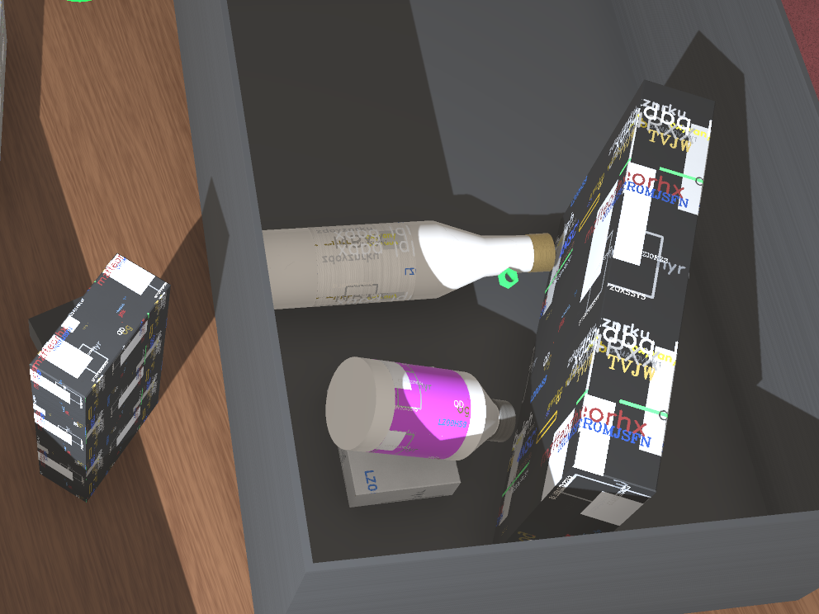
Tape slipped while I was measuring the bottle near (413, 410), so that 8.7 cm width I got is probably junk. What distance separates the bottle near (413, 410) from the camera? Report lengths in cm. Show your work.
Real size: about 6.2 cm
Opposite edges: (415, 456), (426, 366)
Size in the image = sqrt((426 - 415)^2 + (456 - 366)^2) = 91 px
Focal length: about 1360 px
Distance from the camera = focal length * real size / size in the image = 1360 * 6.2 / 91 = 92.7 cm
